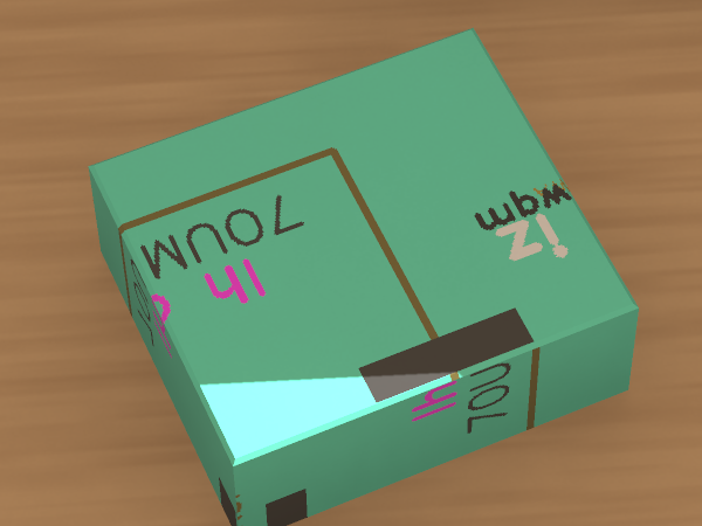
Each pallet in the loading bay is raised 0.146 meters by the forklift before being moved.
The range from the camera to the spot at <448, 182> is 0.531 meters.
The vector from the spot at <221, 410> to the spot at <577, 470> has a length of 0.07 meters.
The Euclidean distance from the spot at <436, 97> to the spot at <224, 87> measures 0.057 meters.
